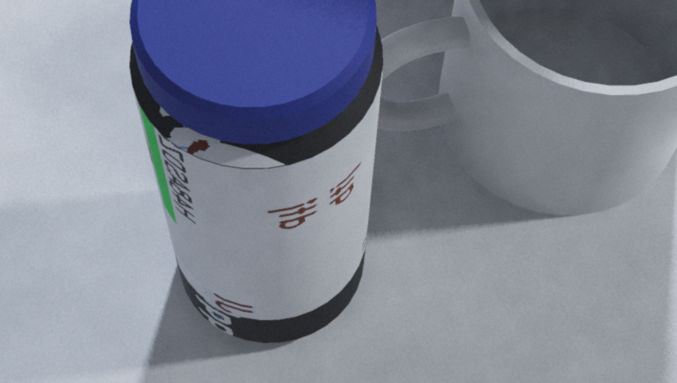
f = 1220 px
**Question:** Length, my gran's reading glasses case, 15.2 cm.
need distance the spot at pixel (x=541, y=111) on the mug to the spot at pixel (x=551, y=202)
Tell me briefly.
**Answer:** Straight line: 5.5 cm.

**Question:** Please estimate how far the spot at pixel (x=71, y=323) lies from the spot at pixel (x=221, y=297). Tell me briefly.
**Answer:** 6.4 cm or so.

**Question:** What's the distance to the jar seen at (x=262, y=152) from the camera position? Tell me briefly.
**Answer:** 27.8 cm.

